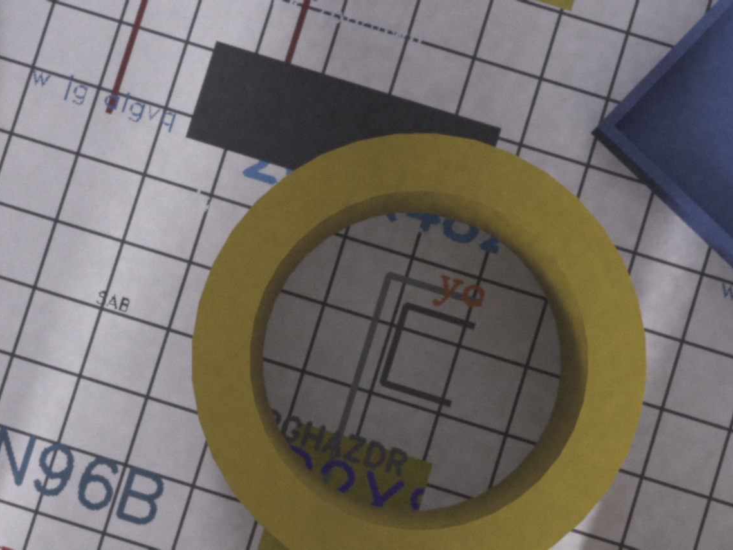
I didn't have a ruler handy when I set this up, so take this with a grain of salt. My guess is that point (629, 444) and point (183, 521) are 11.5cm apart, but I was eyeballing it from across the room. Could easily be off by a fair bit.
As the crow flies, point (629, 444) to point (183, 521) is 11.7cm.
